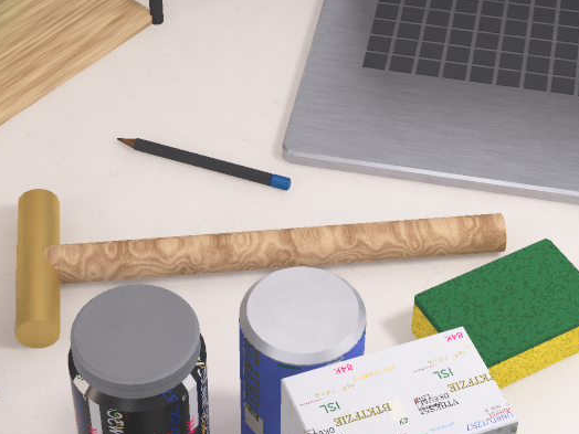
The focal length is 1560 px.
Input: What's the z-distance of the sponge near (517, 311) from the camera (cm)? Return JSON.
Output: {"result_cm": 92.5}
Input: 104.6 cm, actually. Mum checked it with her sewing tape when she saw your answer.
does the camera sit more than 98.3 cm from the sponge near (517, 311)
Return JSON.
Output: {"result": true}
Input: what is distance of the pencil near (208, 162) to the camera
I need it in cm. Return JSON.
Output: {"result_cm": 118.3}
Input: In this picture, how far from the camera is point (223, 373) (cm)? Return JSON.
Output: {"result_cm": 105.5}
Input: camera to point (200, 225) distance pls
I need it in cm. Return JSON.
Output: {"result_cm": 114.9}
